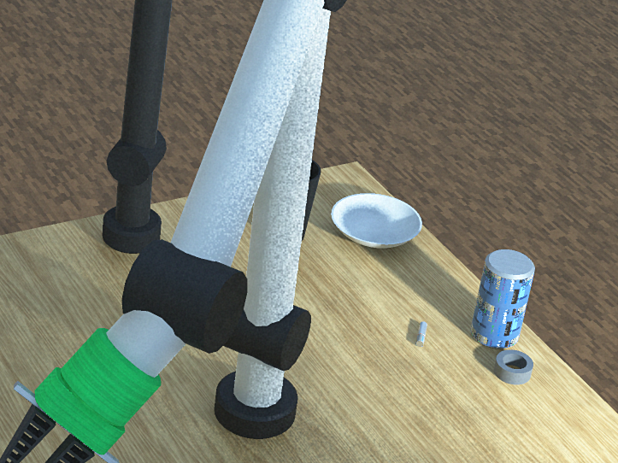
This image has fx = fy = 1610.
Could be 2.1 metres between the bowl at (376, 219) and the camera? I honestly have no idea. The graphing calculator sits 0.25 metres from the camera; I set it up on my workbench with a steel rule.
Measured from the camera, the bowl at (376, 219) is 2.37 metres away.
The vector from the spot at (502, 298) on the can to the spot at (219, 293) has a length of 0.8 metres.
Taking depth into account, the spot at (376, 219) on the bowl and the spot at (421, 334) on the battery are 0.28 metres apart.
